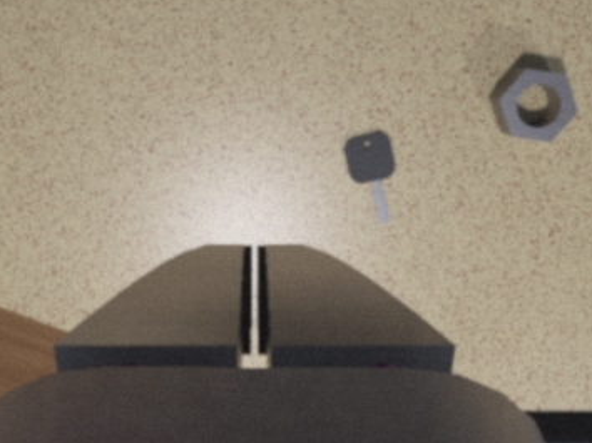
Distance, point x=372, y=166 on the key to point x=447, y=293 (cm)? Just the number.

9.4

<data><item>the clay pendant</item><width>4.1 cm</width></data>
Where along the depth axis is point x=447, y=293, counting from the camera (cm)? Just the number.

43.3

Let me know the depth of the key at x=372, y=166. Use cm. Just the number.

40.7

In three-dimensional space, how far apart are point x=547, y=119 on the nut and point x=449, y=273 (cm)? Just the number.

10.9

